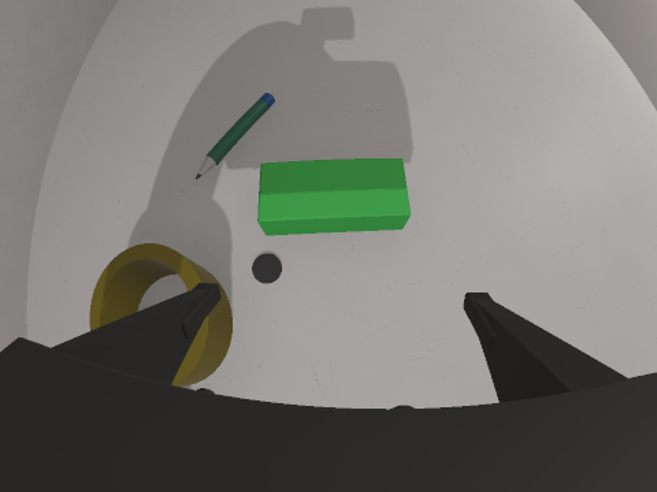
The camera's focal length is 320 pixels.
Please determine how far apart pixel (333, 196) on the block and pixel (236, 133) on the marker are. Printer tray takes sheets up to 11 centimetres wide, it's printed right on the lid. It comes to 11.3 centimetres.
